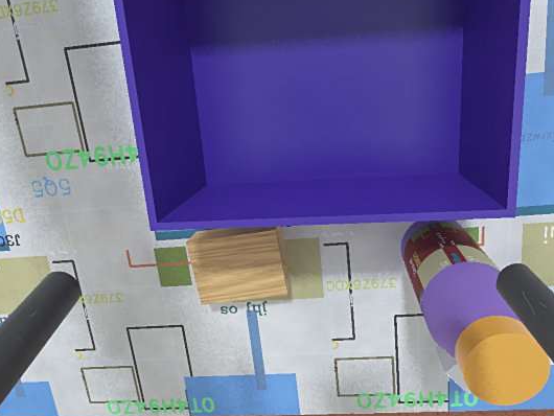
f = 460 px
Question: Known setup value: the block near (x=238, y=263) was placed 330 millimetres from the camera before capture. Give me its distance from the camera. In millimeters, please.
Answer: 330 millimetres

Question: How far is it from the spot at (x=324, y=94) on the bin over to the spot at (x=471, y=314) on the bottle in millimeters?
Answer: about 174 millimetres

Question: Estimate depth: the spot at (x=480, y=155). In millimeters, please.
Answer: about 264 millimetres

